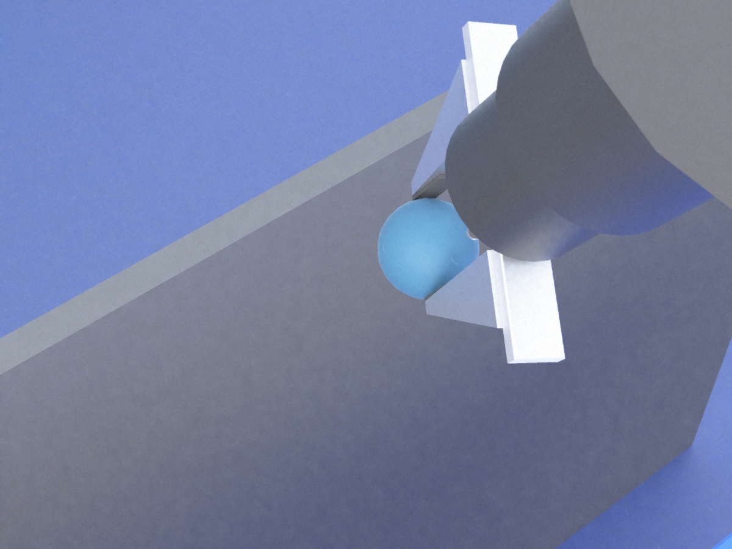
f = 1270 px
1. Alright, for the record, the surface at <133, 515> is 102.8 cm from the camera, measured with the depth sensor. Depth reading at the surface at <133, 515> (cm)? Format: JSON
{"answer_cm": 102.8}
